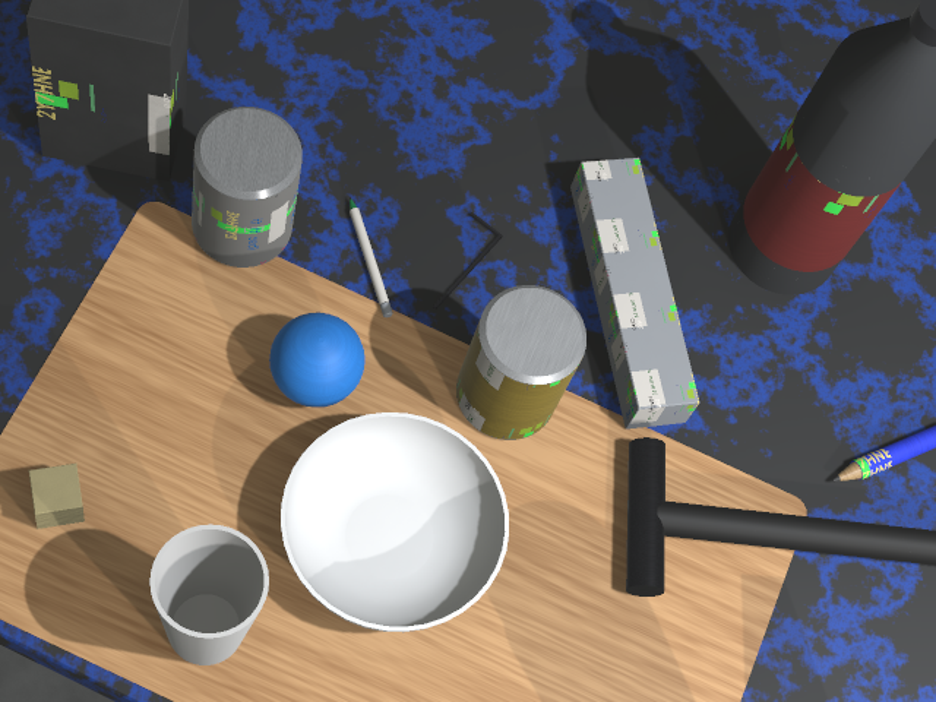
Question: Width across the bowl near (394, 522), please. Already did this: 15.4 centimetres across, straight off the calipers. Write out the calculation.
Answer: Real span ≈ 15.4 cm (given)
Answer: 15.4 cm
